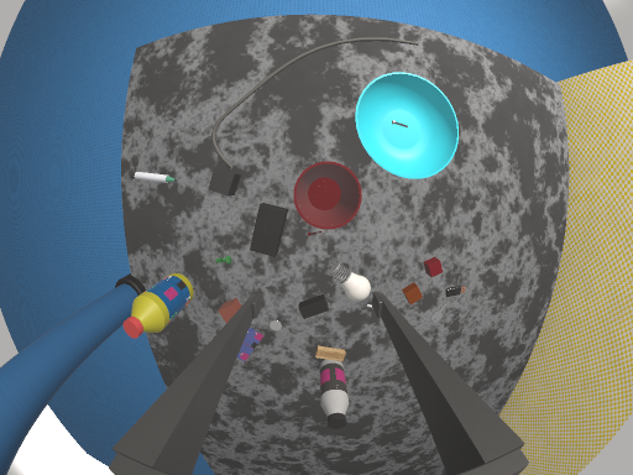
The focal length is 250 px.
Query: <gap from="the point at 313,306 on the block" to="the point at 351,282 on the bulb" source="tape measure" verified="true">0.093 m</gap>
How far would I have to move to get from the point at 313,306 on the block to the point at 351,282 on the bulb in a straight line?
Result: 0.093 m
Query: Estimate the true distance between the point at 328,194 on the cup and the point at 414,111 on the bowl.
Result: 0.247 m
